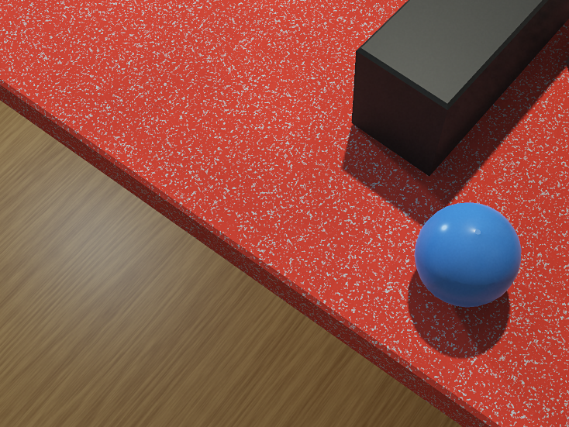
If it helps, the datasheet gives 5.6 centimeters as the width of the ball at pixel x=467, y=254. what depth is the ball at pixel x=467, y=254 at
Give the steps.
True size ~ 5.6 cm (your figure)
Endpoints: (430, 291), (505, 217)
Apparent size = sqrt((505 - 430)**2 + (291 - 217)**2) = 105 px
Focal length ~ 680 px
Depth = focal length * true size / apparent size = 680 * 5.6 / 105 = 36.3 cm
